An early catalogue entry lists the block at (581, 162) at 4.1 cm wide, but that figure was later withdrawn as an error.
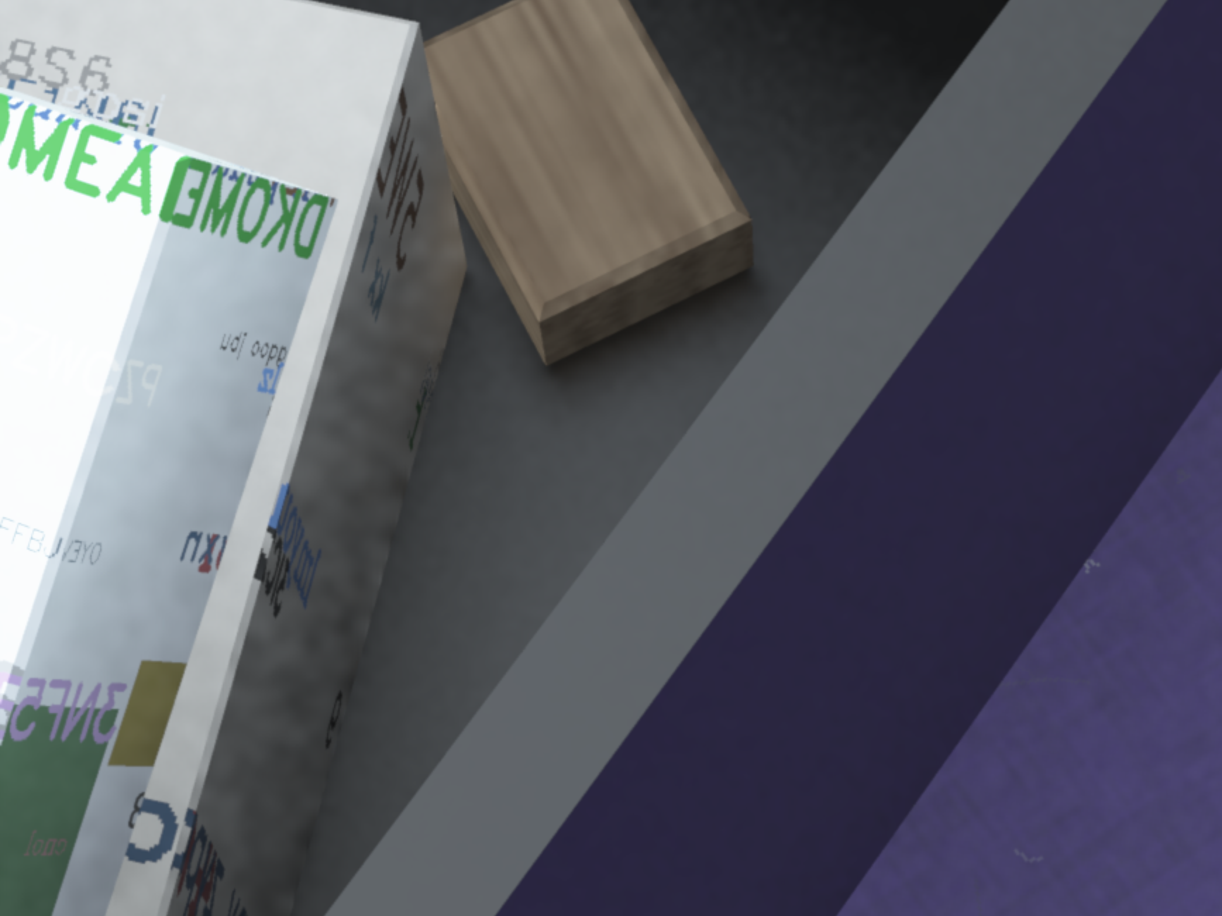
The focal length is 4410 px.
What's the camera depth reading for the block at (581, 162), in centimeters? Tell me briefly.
About 55.4 centimetres.

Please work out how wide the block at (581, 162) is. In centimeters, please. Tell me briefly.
Close to 3.1 centimetres.

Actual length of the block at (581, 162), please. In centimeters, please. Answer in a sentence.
It's 4.4 centimetres long.

